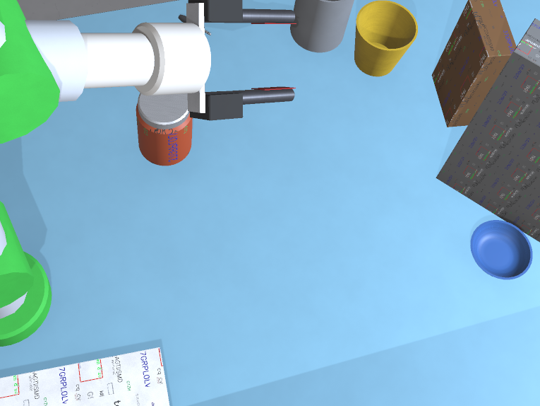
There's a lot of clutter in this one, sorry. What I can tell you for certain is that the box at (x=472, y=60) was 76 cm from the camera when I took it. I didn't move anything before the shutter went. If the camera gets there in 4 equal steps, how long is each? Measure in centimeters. 19 cm.
